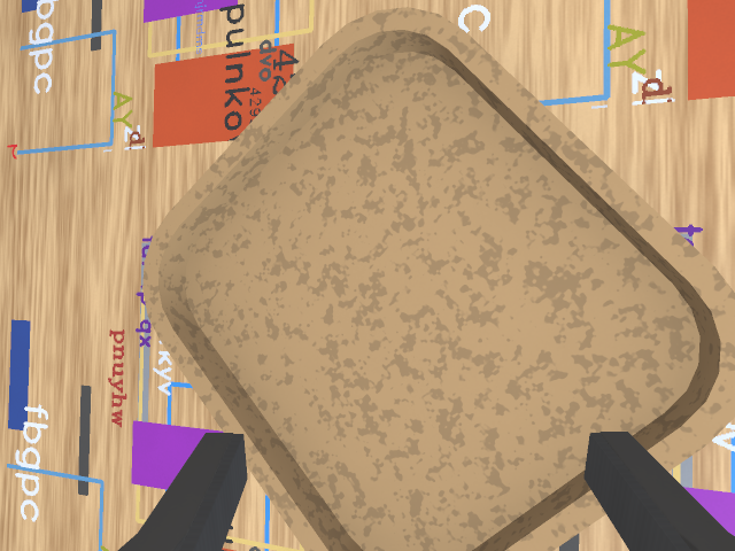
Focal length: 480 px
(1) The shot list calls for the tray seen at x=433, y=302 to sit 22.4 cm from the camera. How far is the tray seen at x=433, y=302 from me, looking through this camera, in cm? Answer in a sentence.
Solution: The z-distance from the camera to the tray seen at x=433, y=302 is 16 centimeters.
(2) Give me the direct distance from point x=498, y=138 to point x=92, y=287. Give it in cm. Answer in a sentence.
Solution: A string stretched from point x=498, y=138 to point x=92, y=287 would measure 17.7 centimeters.
